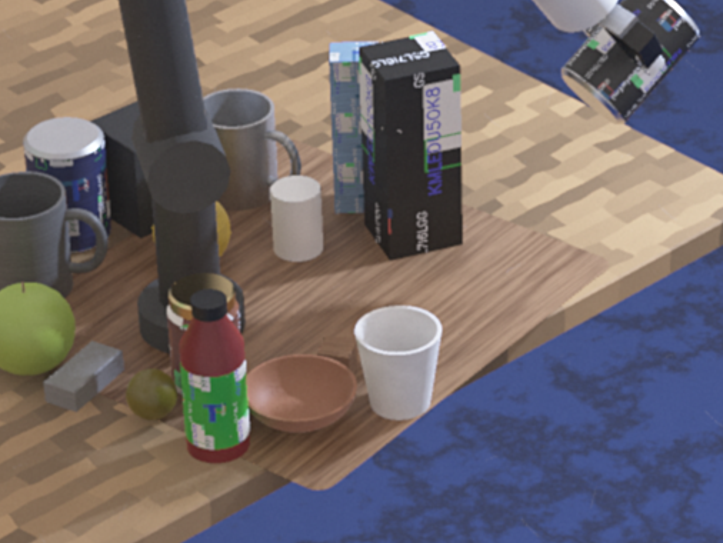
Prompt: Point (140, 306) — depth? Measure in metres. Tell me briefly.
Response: Its depth is about 2.75 metres.

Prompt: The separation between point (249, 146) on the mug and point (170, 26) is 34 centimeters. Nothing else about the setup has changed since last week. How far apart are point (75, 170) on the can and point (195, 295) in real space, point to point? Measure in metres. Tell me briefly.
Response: 0.32 metres

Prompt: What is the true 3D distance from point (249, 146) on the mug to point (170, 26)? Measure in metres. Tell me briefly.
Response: I'll go with the given 0.34 metres.

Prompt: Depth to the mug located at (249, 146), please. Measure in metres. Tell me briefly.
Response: The depth is 2.86 metres.

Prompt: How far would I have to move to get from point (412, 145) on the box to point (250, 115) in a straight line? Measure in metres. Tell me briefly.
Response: It comes to 0.22 metres.

